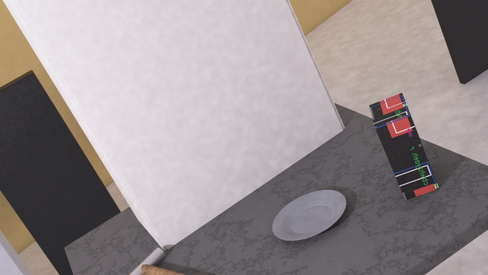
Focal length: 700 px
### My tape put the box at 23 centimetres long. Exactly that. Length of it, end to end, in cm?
23 centimetres

